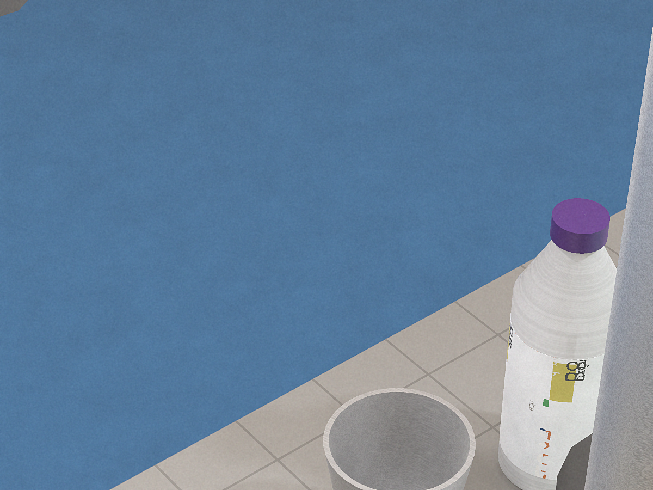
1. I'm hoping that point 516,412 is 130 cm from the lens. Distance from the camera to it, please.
Roughly 101.2 cm from the viewpoint.
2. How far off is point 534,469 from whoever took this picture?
Looks like 102.6 cm.
